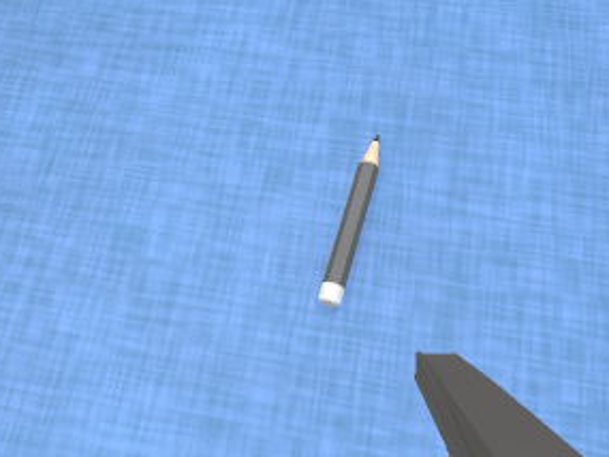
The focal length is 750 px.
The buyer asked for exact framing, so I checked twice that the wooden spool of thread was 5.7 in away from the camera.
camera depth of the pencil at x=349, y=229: 14 in.
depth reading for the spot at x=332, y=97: 15.6 in.
